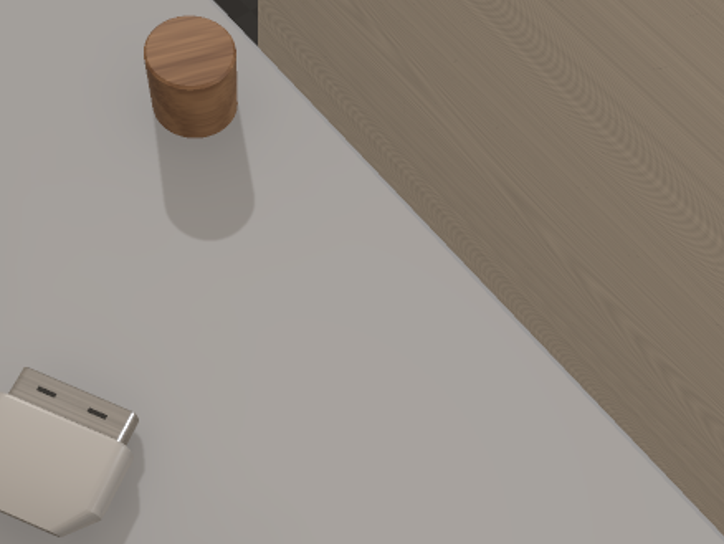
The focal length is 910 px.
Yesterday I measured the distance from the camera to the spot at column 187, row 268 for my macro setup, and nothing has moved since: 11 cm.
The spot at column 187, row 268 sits 11 cm from the camera.
